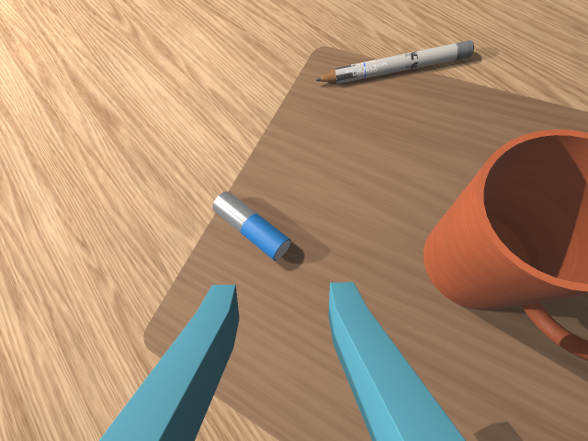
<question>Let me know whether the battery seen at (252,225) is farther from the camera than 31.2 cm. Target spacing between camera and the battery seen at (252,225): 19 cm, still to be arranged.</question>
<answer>nope</answer>
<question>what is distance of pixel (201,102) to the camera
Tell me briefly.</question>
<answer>Its depth is about 32.6 cm.</answer>
